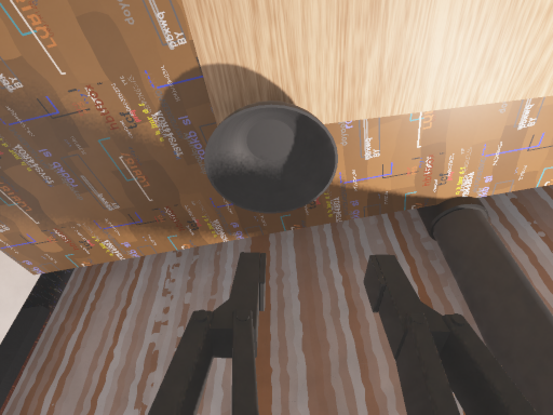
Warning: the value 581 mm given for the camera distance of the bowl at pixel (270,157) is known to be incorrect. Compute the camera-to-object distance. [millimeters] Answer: 428
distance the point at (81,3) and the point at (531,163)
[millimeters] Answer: 576
